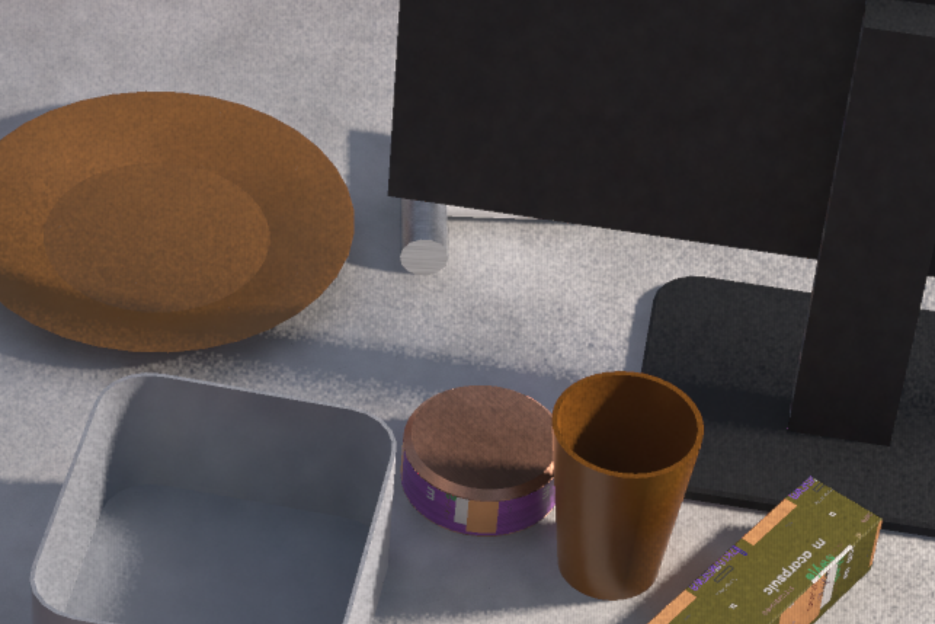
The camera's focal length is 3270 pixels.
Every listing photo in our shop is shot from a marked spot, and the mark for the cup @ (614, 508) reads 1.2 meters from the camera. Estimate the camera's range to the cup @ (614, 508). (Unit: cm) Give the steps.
Depth = 120.0 cm (your figure)
No estimate is needed, so the answer is 120.0 cm.
